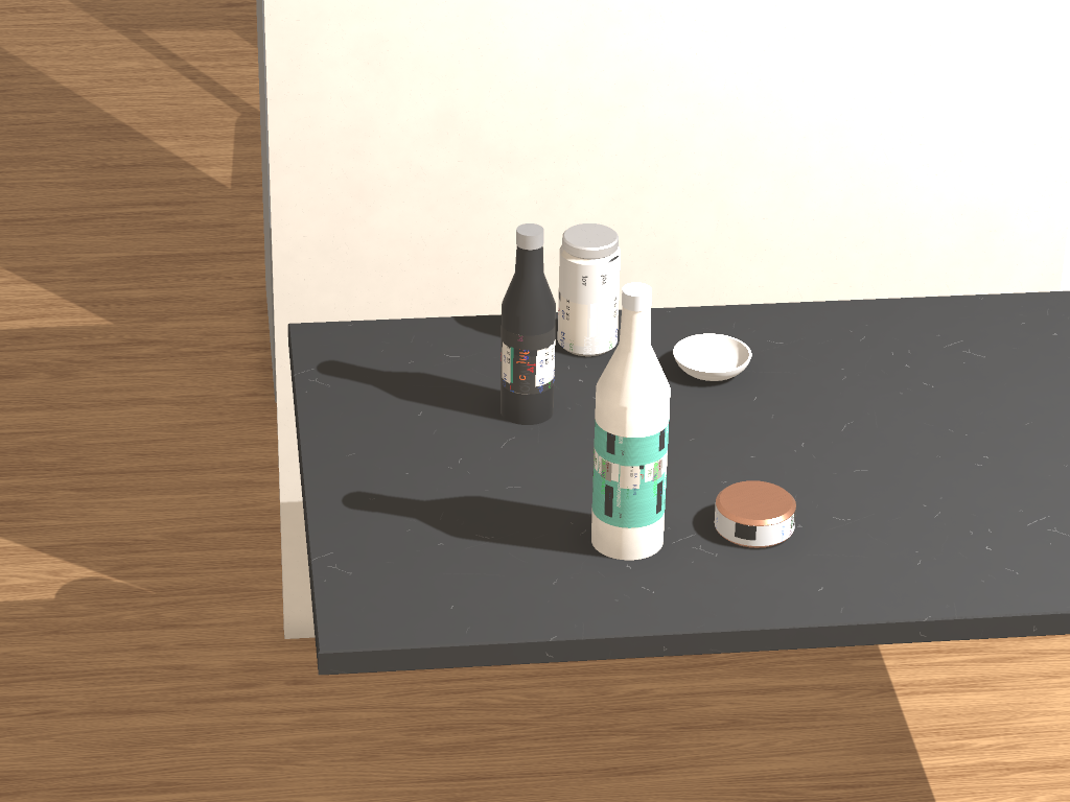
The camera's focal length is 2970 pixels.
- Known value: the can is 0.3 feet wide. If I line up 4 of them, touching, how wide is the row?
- 1.2 feet
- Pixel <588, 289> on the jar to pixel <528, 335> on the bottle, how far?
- 0.6 feet
